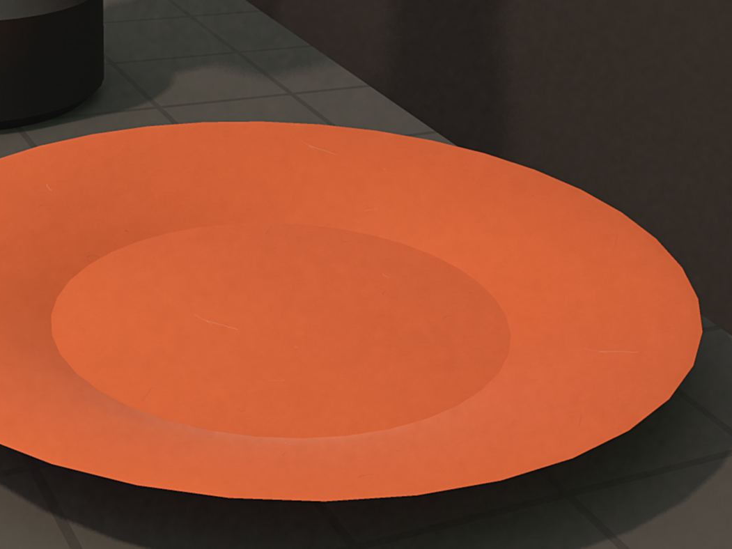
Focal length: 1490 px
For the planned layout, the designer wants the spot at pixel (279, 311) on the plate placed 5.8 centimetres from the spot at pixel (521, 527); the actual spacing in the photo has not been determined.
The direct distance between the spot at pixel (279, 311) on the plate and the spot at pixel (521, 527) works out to 7.8 centimetres.
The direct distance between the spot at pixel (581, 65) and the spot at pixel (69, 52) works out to 18.4 centimetres.
